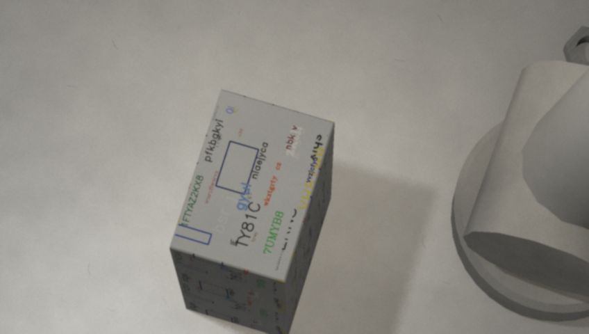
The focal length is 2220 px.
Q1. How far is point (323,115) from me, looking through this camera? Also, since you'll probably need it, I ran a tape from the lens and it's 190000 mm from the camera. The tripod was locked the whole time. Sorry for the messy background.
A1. 190000 mm can't be right. It looks like about 1299 mm.

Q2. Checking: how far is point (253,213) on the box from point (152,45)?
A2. 227 mm

